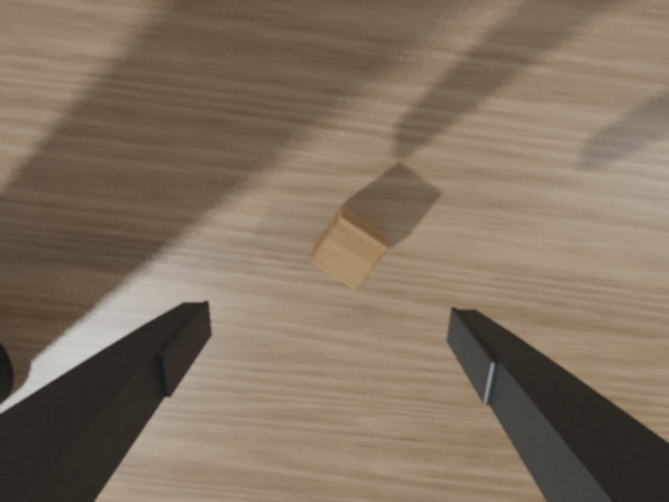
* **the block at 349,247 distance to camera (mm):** 150
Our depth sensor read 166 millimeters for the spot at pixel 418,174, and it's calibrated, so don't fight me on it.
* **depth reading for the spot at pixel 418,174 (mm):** 166
